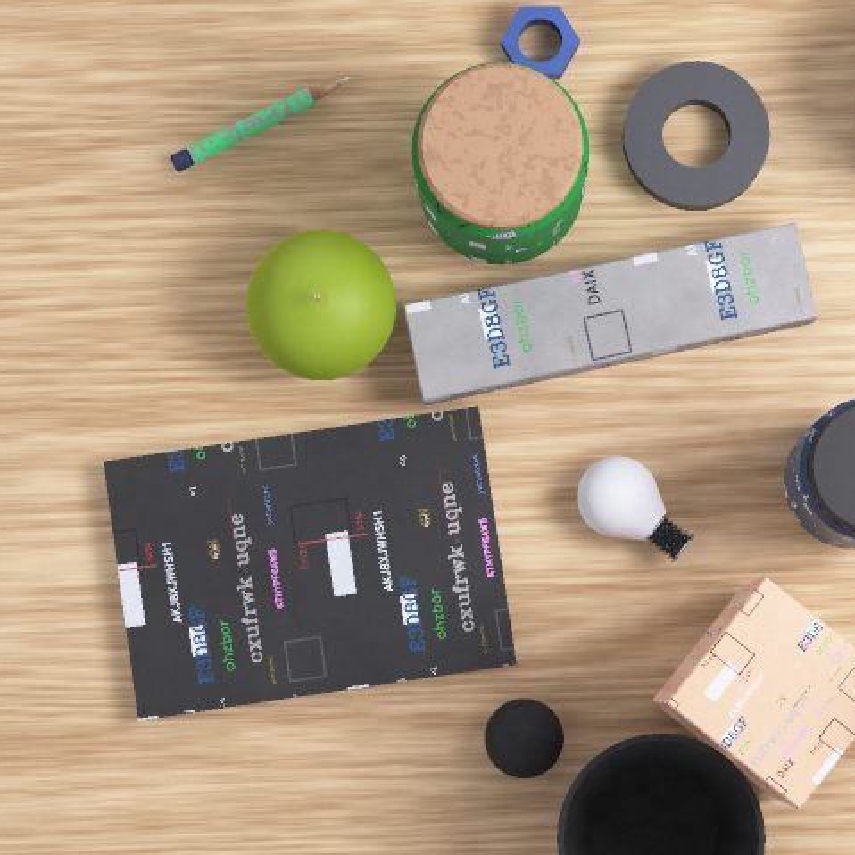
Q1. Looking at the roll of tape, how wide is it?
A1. ~7 cm.

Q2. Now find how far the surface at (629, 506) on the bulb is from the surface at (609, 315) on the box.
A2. ~9 cm.

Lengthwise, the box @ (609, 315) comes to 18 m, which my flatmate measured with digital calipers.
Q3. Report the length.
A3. I think there's been a mix-up: it looks like 18 cm, not 18 m.

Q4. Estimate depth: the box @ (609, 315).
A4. ~186 cm.

